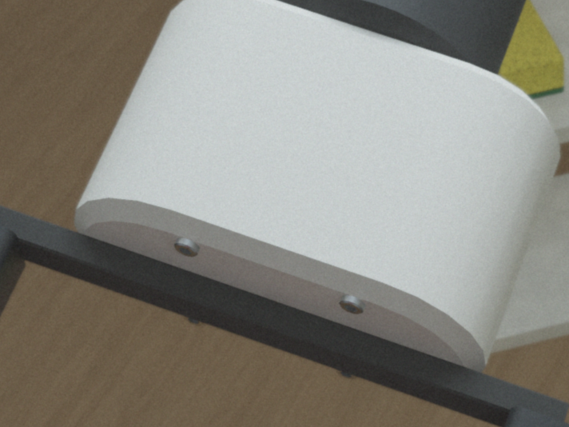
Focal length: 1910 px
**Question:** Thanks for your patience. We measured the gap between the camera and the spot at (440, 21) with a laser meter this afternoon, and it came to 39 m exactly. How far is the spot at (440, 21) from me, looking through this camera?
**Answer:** It looks closer to 38.7 cm, so I'd double-check that 39 m.

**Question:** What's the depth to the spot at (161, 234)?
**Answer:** Its depth is about 37.1 cm.

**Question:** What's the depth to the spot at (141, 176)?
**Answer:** Looks like 37.3 cm.

